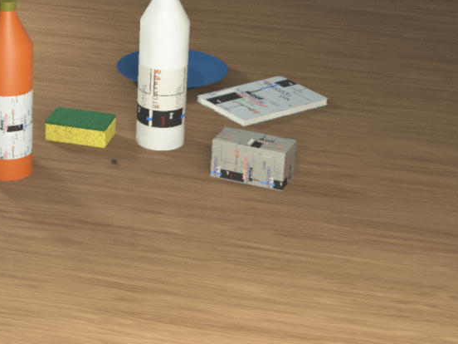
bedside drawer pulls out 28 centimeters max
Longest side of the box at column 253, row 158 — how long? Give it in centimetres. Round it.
14 centimeters

